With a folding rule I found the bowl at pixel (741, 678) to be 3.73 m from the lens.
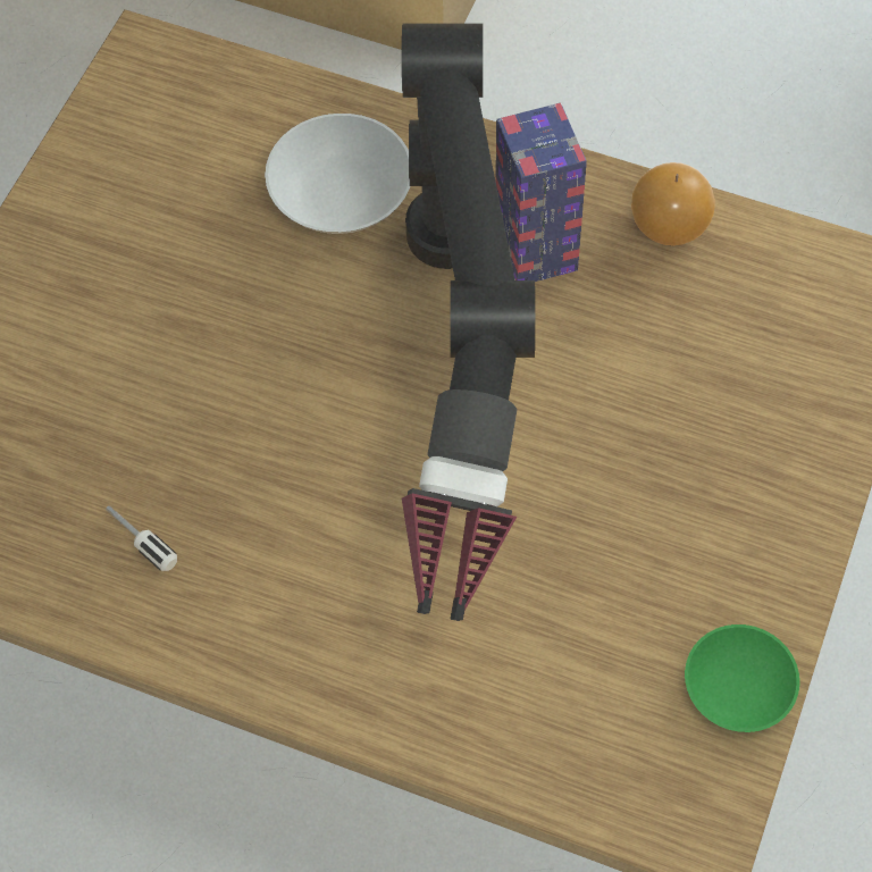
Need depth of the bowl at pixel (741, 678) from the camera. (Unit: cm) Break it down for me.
Distance from the camera ≈ 373.0 cm (from the question)
No estimate is needed, so the answer is 373.0 cm.
